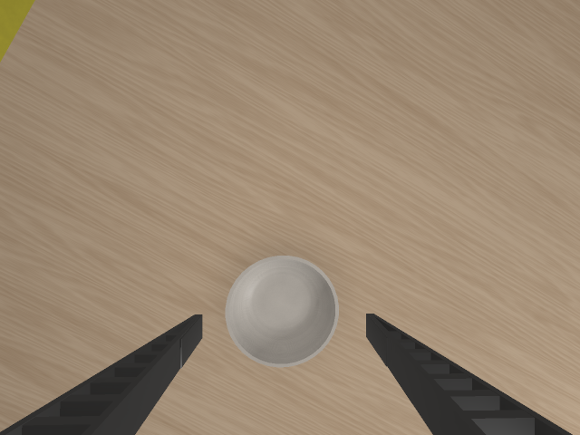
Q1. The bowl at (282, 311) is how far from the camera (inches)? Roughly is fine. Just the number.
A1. 8

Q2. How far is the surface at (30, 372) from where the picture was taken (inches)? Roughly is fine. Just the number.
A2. 8

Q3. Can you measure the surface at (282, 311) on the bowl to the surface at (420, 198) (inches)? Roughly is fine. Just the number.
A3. 7

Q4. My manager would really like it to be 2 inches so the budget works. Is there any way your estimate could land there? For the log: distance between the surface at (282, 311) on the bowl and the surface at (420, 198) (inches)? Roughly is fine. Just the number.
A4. 7

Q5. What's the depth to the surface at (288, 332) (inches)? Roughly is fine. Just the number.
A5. 8

